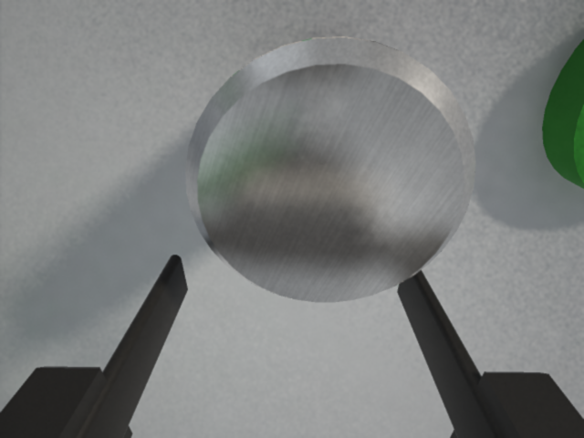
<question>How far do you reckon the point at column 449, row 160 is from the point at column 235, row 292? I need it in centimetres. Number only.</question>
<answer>21.7</answer>
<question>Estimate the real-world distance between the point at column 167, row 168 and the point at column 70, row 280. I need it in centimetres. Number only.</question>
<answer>14.4</answer>
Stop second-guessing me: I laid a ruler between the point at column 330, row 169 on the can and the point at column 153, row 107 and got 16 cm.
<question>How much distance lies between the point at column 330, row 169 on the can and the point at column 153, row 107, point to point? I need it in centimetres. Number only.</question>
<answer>16</answer>
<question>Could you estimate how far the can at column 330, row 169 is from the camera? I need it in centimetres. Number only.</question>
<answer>6.5</answer>
